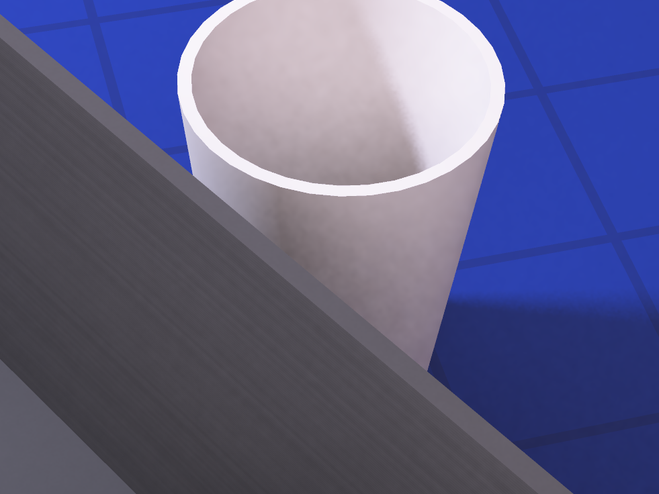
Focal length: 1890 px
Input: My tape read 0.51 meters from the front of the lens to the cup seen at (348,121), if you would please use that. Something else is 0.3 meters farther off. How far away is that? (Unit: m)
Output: That comes to 0.81 meters.
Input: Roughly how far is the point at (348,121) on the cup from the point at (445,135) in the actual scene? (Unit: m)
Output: A string stretched from the point at (348,121) on the cup to the point at (445,135) would measure 0.031 meters.
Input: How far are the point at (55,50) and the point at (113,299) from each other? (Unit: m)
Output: Straight-line distance, the point at (55,50) to the point at (113,299): 0.199 meters.
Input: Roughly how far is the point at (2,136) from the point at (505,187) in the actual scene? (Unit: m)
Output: The point at (2,136) and the point at (505,187) are 0.192 meters apart.
